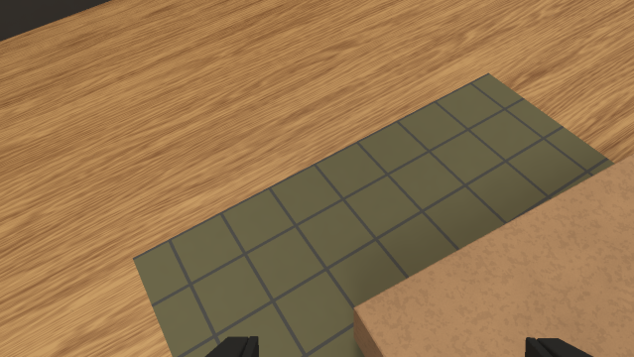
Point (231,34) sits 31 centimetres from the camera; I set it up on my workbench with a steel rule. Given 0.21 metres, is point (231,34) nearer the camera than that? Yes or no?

no

